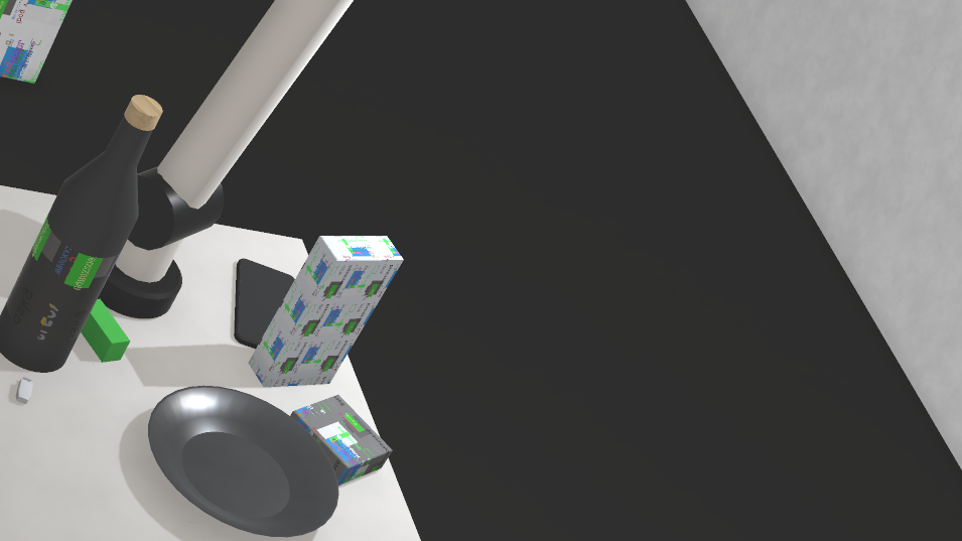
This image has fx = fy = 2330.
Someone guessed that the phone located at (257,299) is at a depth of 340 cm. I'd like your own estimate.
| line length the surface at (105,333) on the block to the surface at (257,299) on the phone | 24 cm |
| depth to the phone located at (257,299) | 247 cm |
